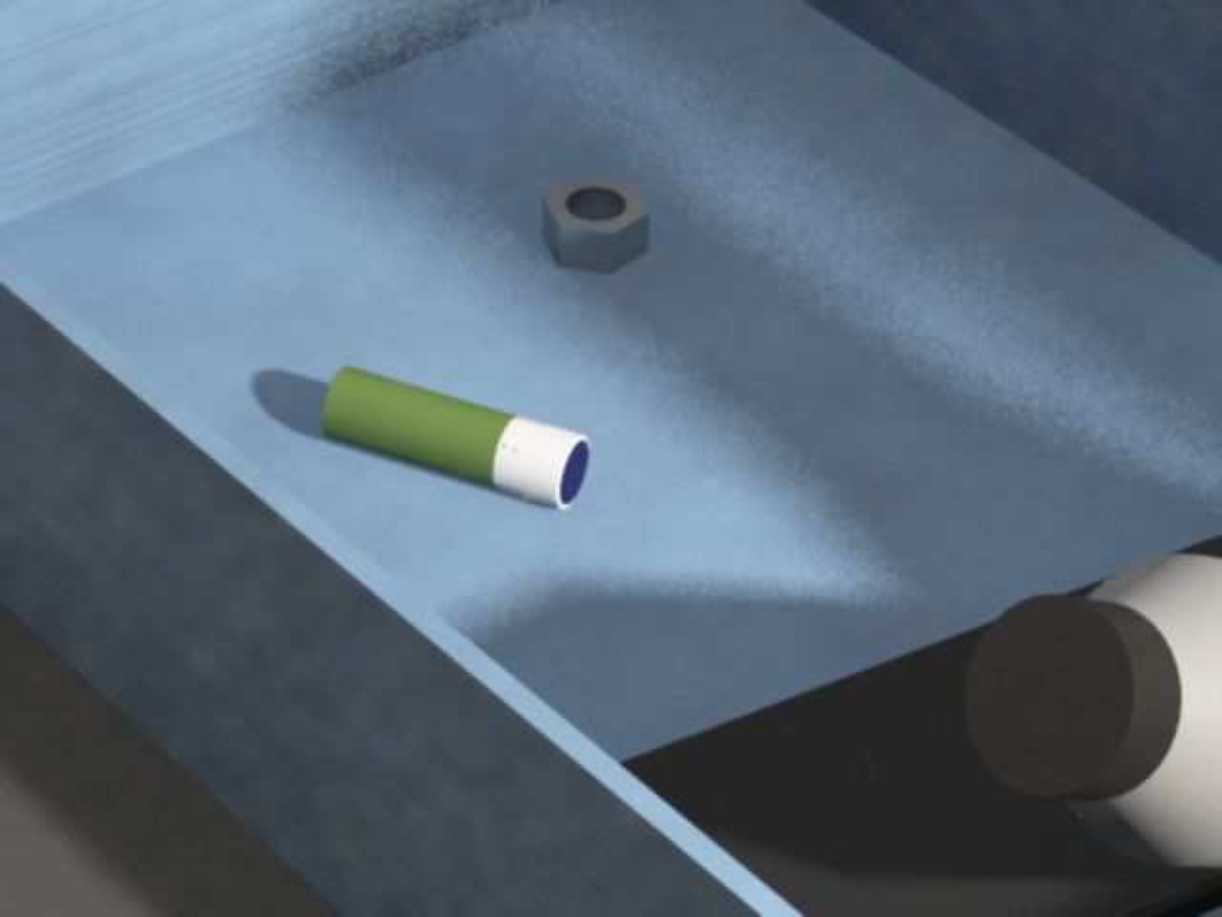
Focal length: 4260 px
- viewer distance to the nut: 0.86 m
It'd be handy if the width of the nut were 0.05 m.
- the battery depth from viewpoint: 0.8 m
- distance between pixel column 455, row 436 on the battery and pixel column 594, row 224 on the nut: 0.08 m
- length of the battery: 0.05 m
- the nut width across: 0.02 m
